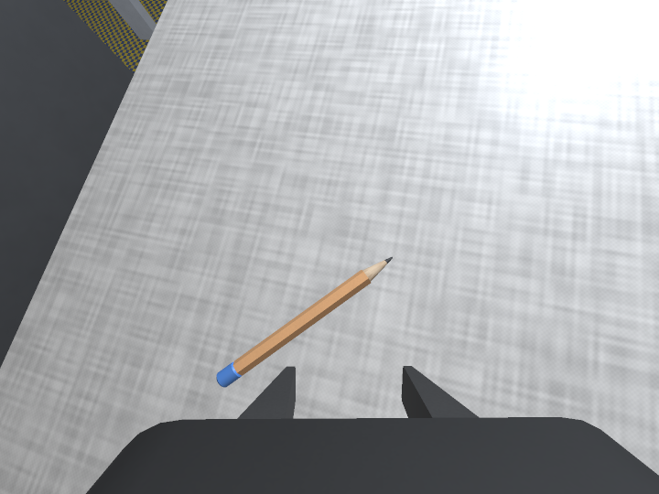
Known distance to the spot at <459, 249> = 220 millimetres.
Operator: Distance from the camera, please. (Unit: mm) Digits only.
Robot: 220
